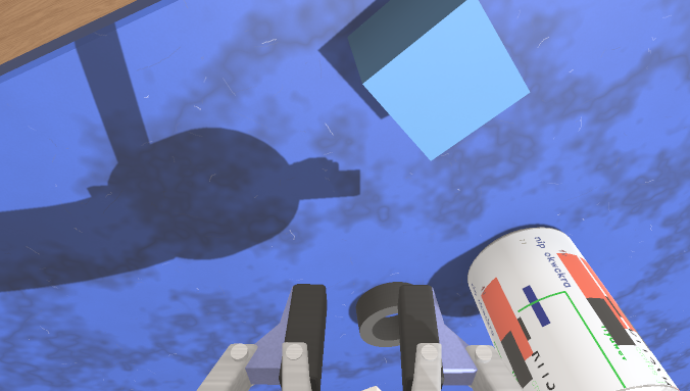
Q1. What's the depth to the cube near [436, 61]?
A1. 13.9 centimetres

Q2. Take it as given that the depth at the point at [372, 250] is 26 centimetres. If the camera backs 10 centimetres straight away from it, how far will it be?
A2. 36 centimetres

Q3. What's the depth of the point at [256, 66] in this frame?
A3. 17.8 centimetres

